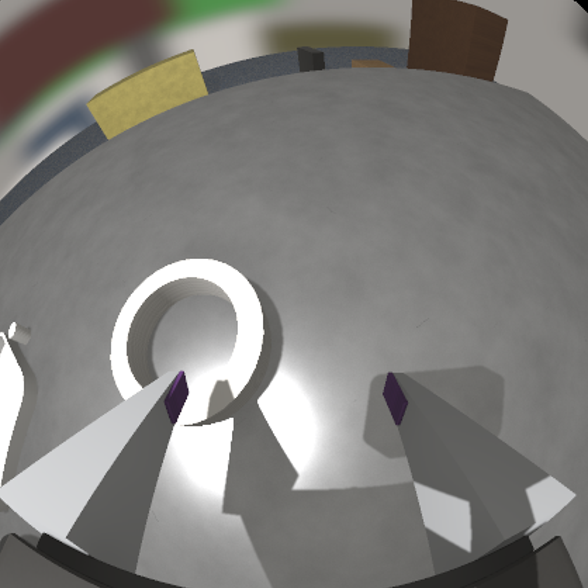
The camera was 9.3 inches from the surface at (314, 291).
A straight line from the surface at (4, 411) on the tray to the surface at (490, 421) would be 23.5 inches long.
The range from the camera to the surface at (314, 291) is 9.3 inches.
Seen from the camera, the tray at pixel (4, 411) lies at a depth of 7.8 inches.
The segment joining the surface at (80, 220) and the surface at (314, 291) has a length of 16.5 inches.
